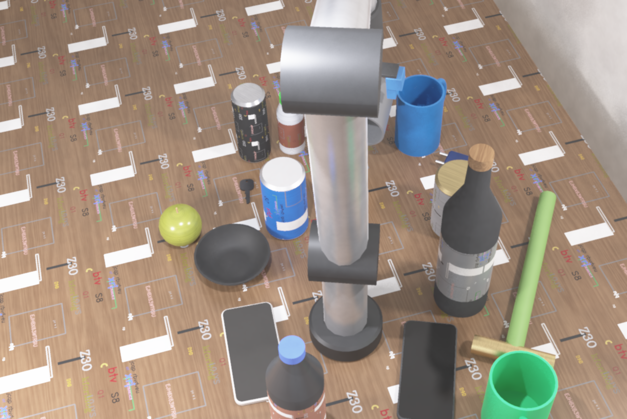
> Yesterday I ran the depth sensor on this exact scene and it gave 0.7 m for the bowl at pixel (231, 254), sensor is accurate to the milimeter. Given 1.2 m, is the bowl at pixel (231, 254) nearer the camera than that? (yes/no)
yes
